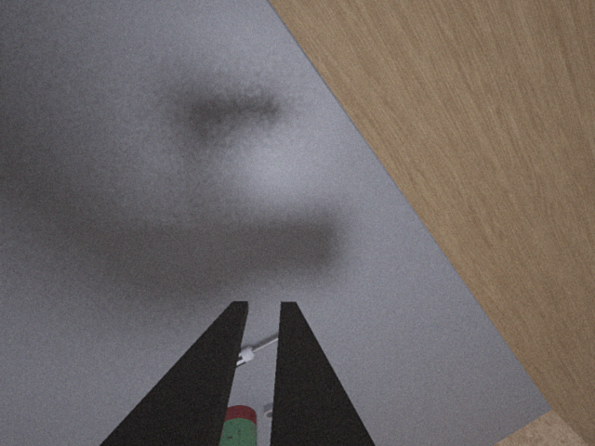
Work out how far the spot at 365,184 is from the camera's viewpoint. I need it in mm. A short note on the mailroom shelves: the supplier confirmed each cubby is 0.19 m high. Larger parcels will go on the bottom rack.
233 millimetres
